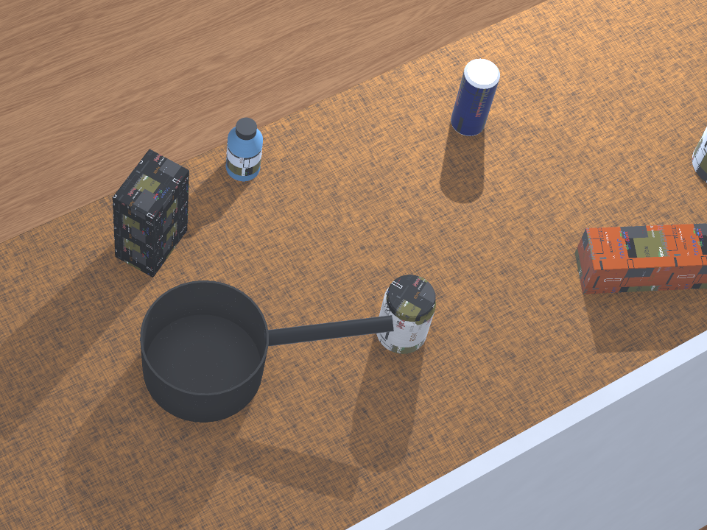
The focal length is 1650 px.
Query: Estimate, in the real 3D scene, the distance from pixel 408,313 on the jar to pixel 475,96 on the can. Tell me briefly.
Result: Around 1.2 feet.
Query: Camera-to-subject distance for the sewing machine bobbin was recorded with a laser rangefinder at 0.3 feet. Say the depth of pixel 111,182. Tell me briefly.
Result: About 10.5 feet from the camera.
